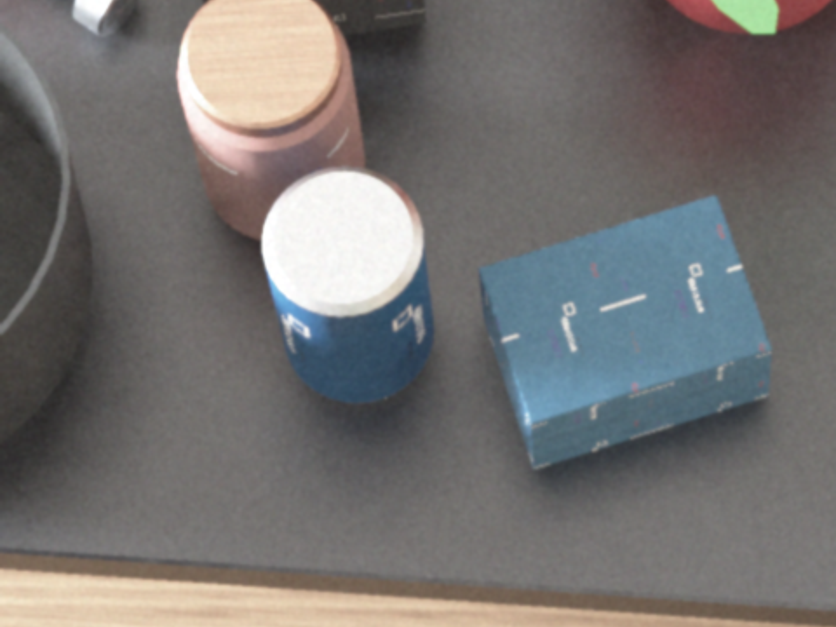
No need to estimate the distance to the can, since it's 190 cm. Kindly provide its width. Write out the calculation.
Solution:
Distance: about 190.0 cm (as stated)
Edges: (273, 294), (427, 274)
Size in pixels = sqrt((427 - 273)^2 + (294 - 274)^2) = 155 px
Focal length: about 4550 px
True size = distance * size in pixels / focal length = 190.0 * 155 / 4550 = 6.5 cm
